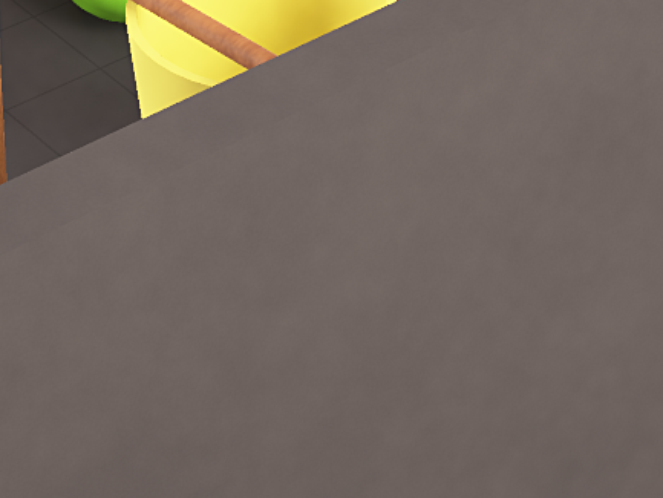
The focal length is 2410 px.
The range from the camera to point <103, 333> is 21.7 in.
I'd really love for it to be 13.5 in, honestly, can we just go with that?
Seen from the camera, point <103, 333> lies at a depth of 21.7 in.
